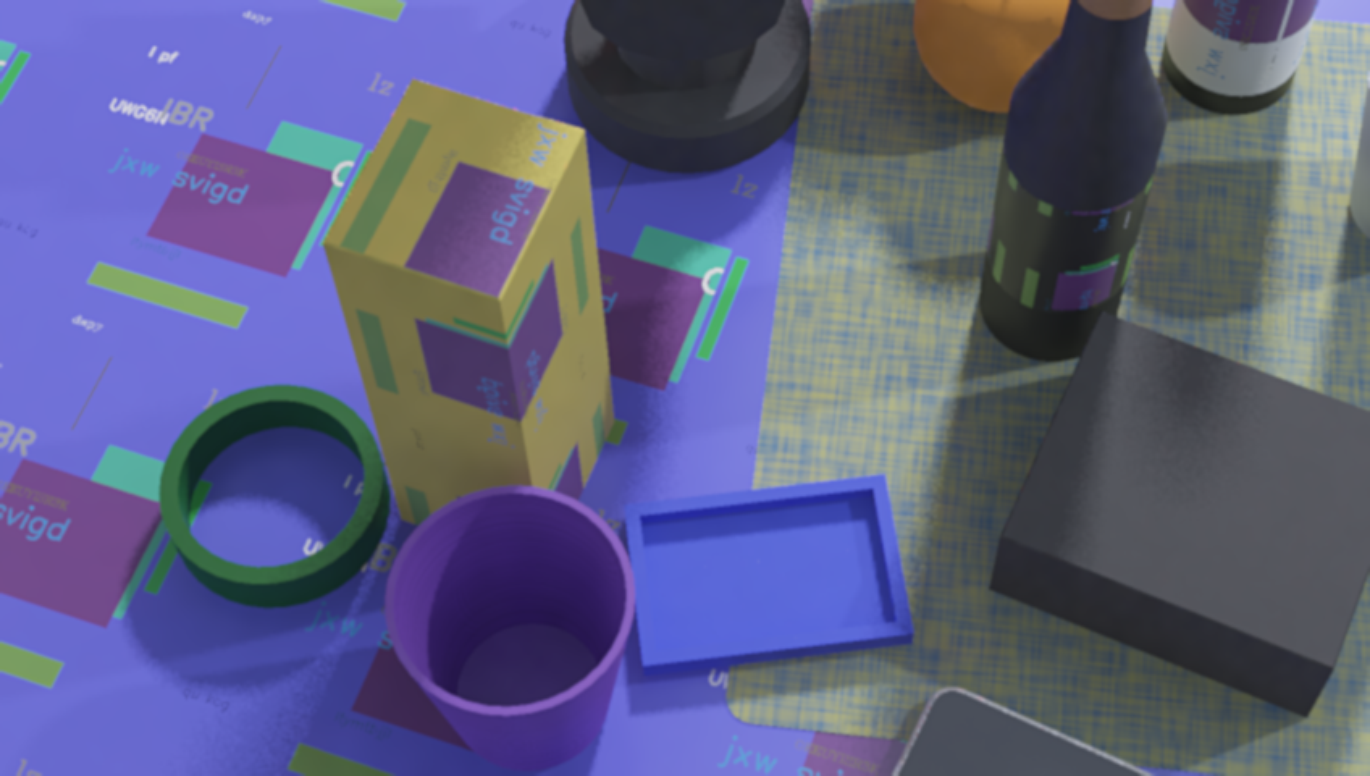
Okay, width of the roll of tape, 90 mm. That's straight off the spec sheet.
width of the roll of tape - 90 mm
